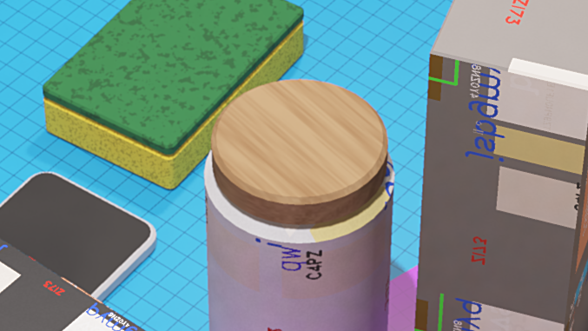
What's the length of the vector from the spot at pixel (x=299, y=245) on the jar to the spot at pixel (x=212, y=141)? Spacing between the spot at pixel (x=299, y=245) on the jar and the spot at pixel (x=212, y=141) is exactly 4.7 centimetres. Based on your figure, 4.7 centimetres.
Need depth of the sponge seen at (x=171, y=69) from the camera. It's 106.6 centimetres away.
